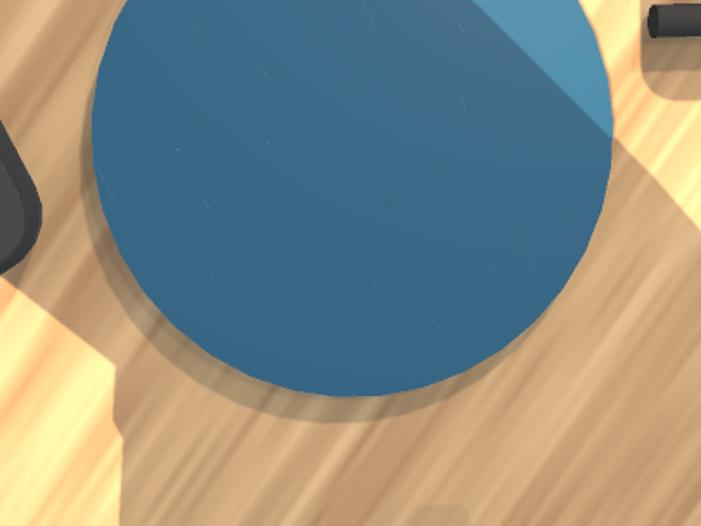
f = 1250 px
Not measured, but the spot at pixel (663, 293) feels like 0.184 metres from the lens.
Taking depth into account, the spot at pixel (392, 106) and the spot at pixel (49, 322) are 0.069 metres apart.
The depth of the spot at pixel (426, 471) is 0.226 metres.
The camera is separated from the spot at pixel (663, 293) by 0.227 metres.
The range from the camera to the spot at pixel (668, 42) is 0.221 metres.
